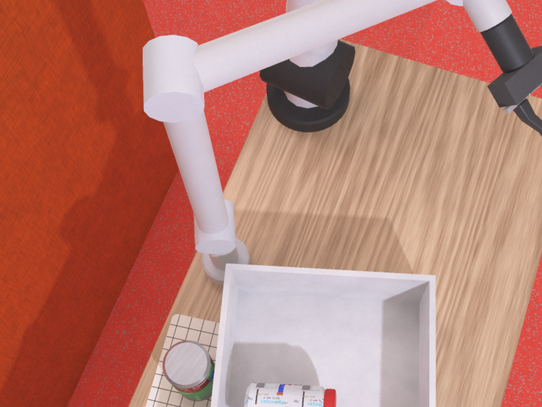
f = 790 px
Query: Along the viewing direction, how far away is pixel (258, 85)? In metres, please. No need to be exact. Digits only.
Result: 2.21
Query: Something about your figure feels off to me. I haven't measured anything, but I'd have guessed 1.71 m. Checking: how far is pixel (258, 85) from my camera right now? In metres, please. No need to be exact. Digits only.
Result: 2.21
